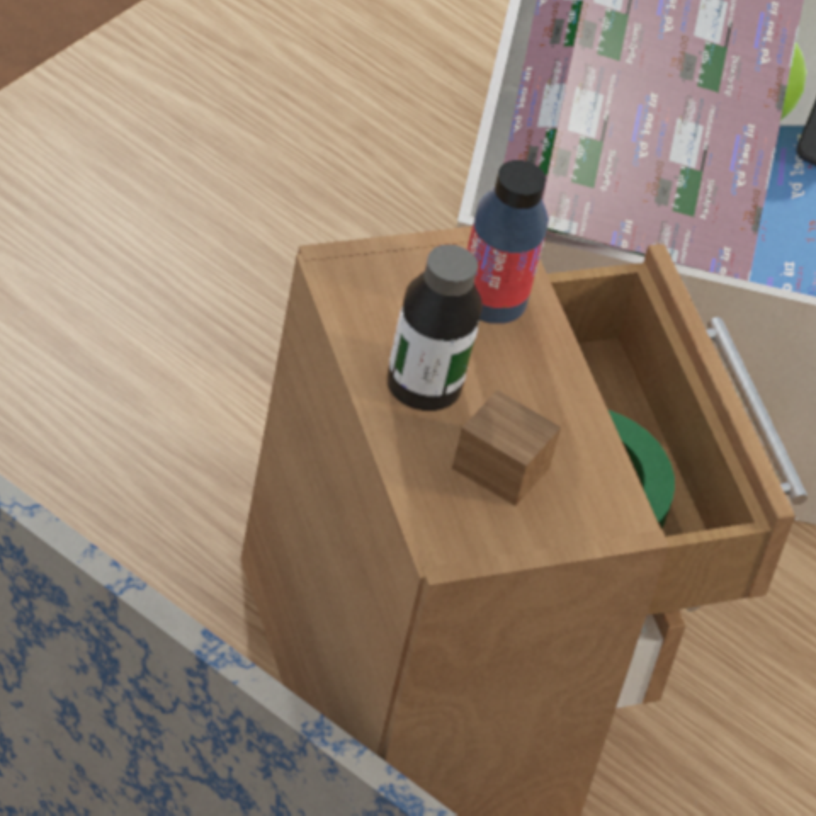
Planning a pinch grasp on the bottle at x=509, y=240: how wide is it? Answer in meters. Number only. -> 0.04
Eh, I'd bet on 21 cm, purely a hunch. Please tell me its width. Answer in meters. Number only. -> 0.04
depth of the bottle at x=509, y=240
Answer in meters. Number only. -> 1.97
